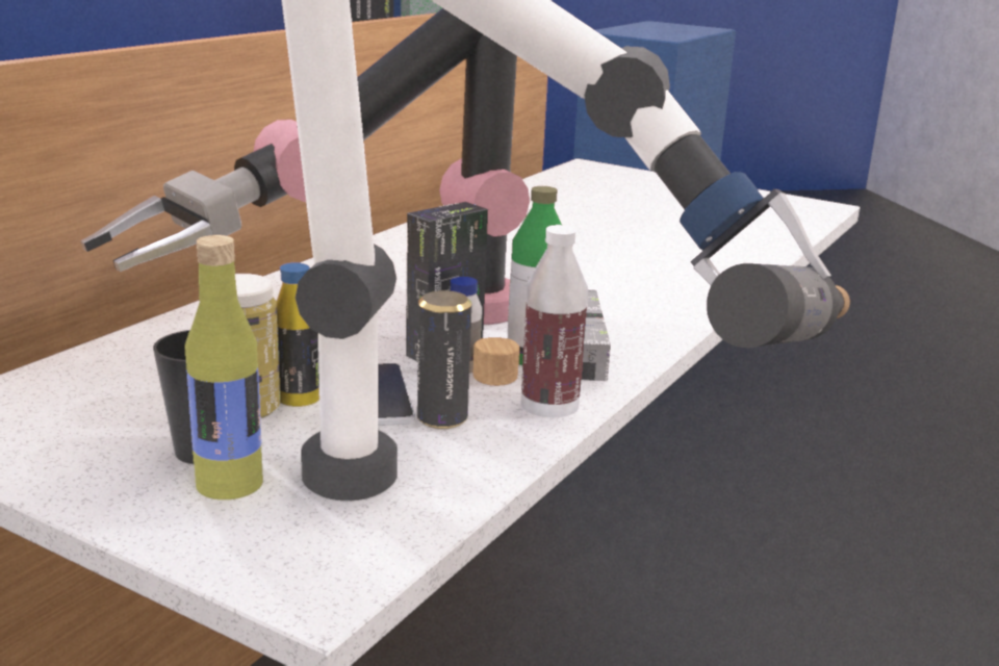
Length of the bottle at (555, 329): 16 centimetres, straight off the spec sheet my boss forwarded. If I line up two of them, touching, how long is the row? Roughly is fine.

32 centimetres

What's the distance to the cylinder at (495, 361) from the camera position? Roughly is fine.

~94 centimetres

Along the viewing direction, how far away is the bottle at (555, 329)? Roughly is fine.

~86 centimetres

